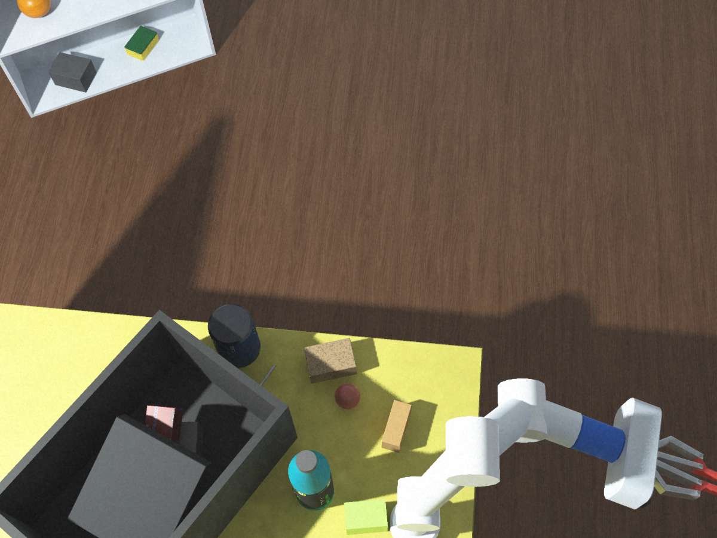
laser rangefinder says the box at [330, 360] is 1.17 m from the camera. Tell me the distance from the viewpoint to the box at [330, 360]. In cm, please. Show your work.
Distance from the camera = 117.0 cm (given)
There's nothing to calculate: the depth is 117.0 cm.
